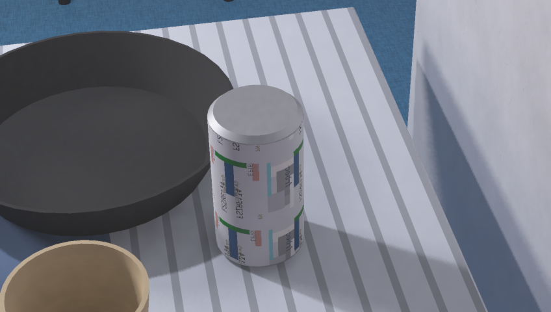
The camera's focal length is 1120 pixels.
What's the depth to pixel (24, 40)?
Depth: 248 centimetres.
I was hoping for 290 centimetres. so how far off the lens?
Its depth is about 248 centimetres.
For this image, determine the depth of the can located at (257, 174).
That's 76.1 centimetres.
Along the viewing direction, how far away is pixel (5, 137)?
The camera is 94 centimetres from pixel (5, 137).
